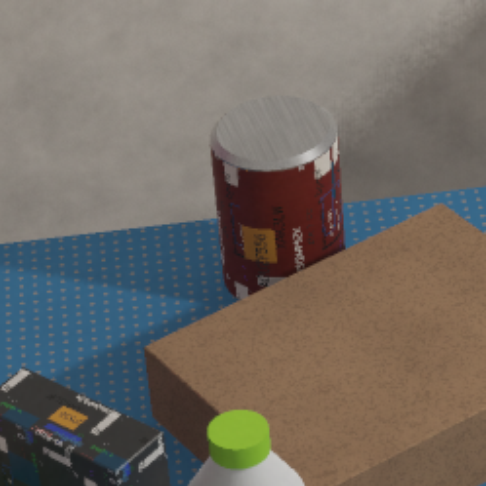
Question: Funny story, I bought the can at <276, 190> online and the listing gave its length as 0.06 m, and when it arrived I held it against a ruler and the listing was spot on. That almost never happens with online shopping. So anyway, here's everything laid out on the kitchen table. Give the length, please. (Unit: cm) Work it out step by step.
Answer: Actual size: about 6.0 cm (your figure)
No estimate is needed, so the answer is 6.0 cm.
